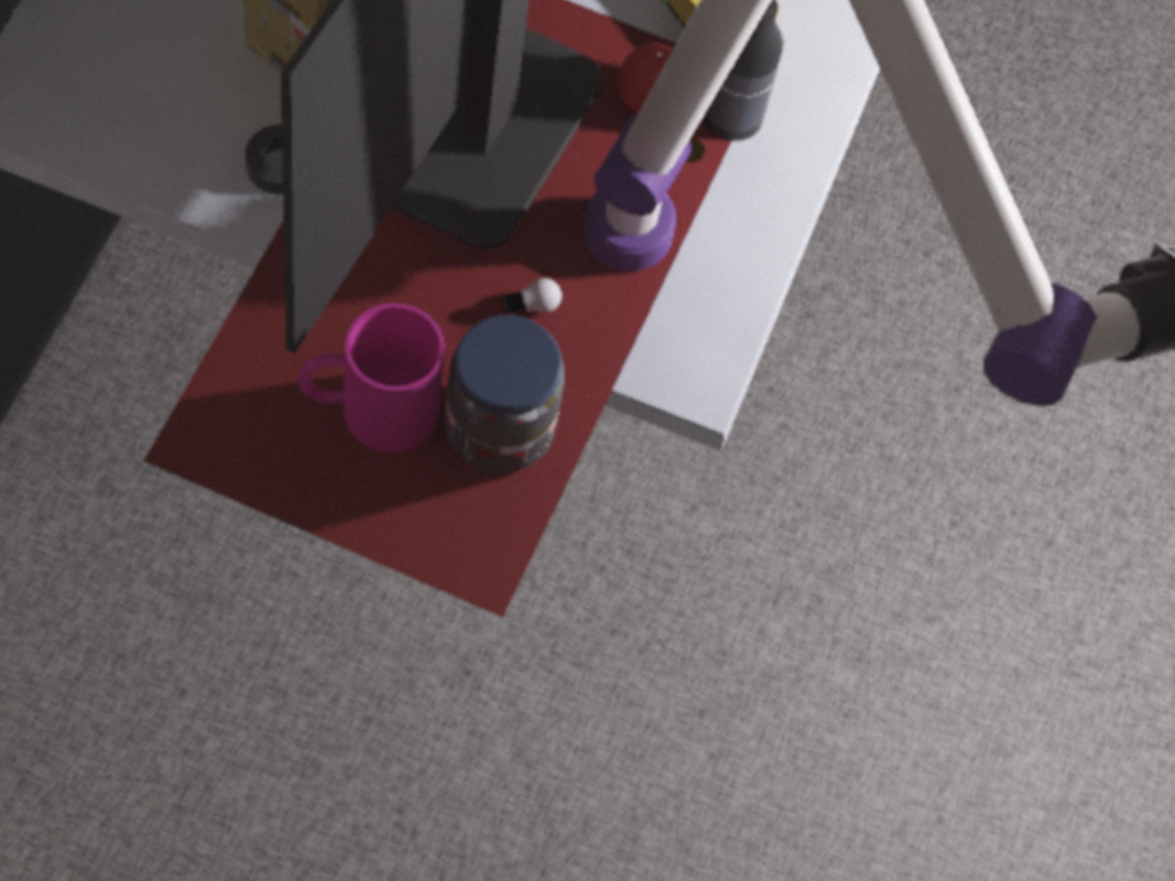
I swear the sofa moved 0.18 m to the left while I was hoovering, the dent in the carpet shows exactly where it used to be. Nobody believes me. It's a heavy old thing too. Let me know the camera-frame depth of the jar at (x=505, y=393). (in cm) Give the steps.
Actual size ≈ 8.6 cm
Edges: (449, 384), (558, 404)
Apparent size = √((558 - 449)² + (404 - 384)²) = 111 px
Focal length ≈ 2540 px
Depth = focal length × actual size / apparent size = 2540 × 8.6 / 111 = 196.8 cm
